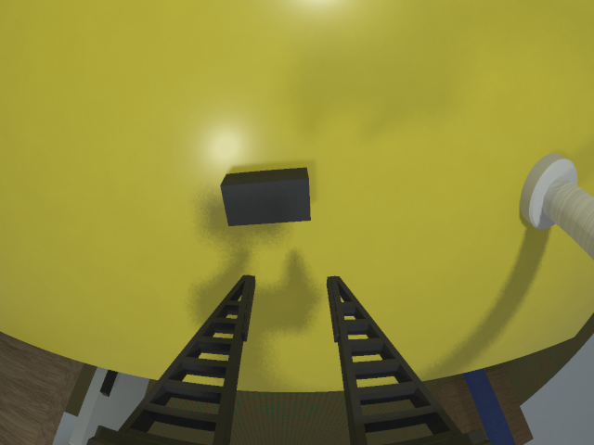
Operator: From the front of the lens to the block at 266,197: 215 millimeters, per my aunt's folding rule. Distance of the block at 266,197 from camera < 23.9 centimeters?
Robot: yes
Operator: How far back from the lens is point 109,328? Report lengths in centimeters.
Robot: ~34.2 centimeters
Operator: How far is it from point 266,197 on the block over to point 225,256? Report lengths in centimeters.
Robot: ~9.3 centimeters
